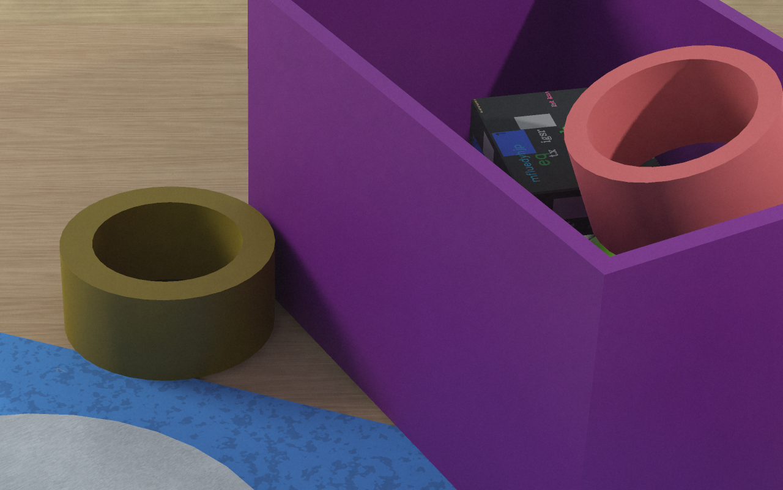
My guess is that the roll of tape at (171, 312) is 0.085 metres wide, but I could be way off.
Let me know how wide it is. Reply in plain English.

I'd estimate 0.106 metres.

